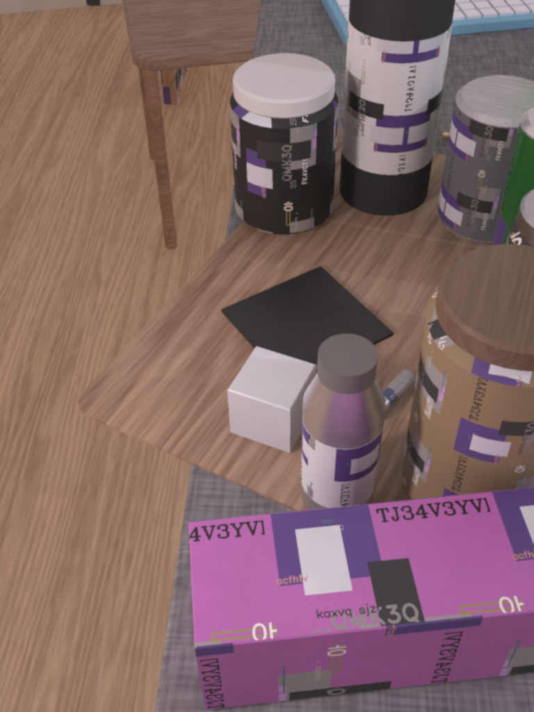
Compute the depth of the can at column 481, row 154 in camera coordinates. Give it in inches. I'd say 24 inches.
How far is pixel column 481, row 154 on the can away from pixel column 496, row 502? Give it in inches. Around 11.8 inches.
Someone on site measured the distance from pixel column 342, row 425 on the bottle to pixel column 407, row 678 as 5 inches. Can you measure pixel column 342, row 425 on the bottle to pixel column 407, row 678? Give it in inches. From what you told me, 5 inches.
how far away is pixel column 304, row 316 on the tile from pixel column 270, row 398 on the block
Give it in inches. Straight line: 4.8 inches.
